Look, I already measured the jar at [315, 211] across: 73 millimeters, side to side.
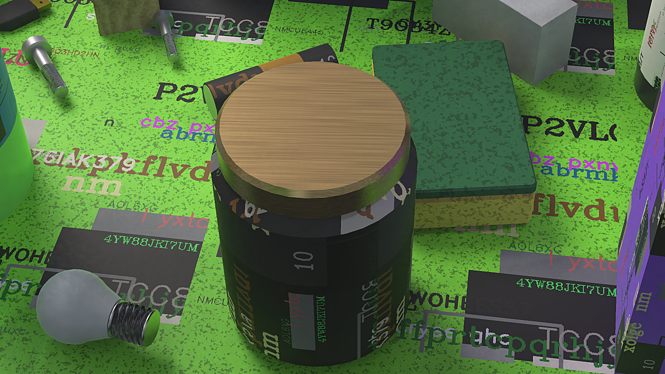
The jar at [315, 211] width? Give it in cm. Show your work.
True span ≈ 7.3 cm (from the question)
No estimate is needed, so the answer is 7.3 cm.
